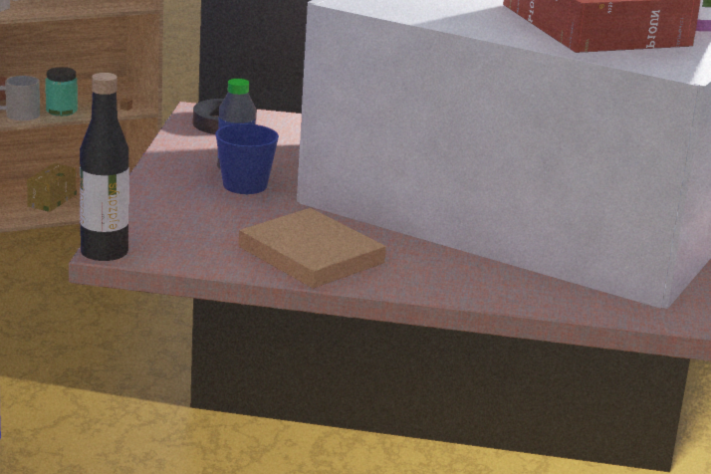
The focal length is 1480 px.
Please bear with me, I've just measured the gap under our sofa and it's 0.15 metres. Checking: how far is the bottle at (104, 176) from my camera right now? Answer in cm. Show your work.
Actual span ~ 5.9 cm
Edge pixels: (80, 166), (128, 166)
Apparent span = 128 - 80 = 48 px
Depth = focal length * actual span / apparent span = 1480 * 5.9 / 48 = 181.9 cm
